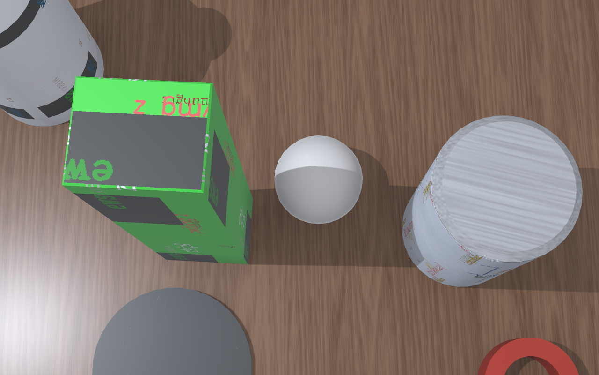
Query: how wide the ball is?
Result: about 4.8 centimeters
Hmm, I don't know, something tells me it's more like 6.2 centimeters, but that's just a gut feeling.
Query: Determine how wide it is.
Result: about 4.8 centimeters
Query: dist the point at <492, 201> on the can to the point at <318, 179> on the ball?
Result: about 10.8 centimeters
